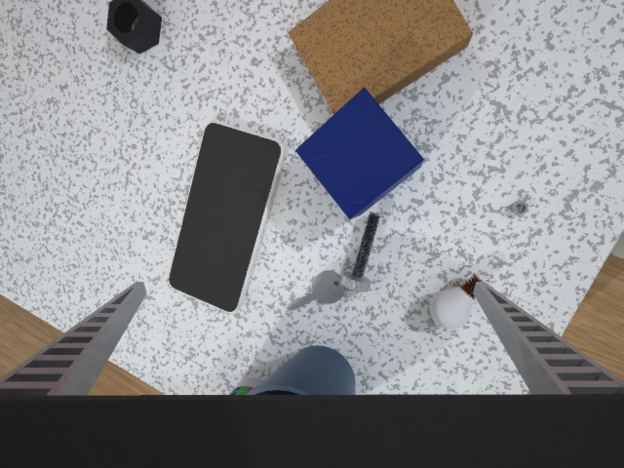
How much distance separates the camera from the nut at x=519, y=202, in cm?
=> 25 cm
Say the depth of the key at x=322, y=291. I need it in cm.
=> 29.7 cm
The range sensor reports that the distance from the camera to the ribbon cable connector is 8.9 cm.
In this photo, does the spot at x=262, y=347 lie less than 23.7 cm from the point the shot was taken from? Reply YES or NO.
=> NO
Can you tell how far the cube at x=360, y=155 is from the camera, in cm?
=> 22.2 cm
